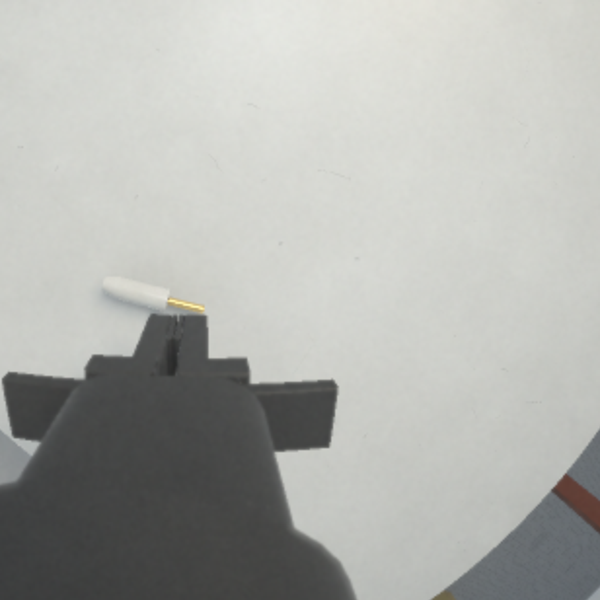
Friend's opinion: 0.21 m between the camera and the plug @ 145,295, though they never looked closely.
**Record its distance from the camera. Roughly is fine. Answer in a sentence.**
The camera is separated from the plug @ 145,295 by 0.18 m.

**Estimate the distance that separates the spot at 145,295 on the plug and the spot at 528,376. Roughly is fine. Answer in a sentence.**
The Euclidean distance from the spot at 145,295 on the plug to the spot at 528,376 measures 0.25 m.

